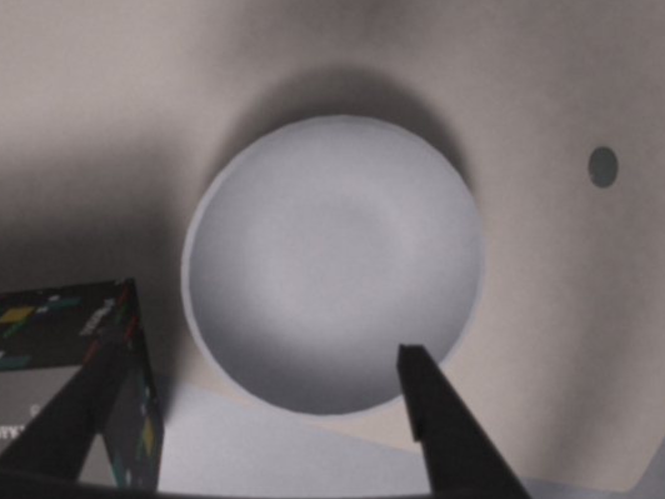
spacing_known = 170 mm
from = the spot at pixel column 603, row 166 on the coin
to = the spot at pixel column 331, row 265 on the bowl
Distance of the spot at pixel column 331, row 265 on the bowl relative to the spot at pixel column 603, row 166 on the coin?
The Euclidean distance from the spot at pixel column 603, row 166 on the coin to the spot at pixel column 331, row 265 on the bowl measures 170 mm.
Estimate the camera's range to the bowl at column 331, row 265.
Along the camera's viewing axis, the bowl at column 331, row 265 is 234 mm out.
